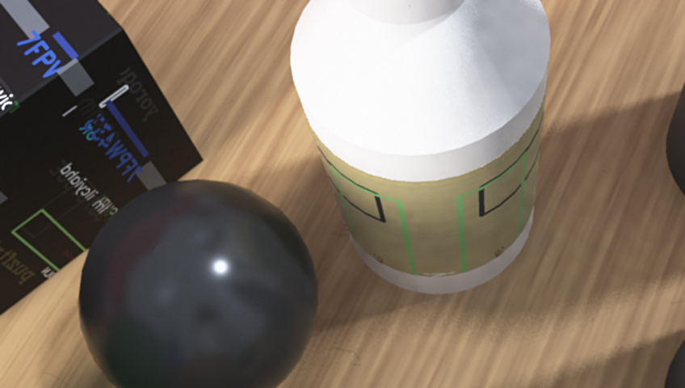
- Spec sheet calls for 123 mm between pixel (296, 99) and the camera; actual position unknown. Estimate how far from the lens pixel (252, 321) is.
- 213 mm.
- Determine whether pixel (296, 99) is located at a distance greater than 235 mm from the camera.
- Yep.
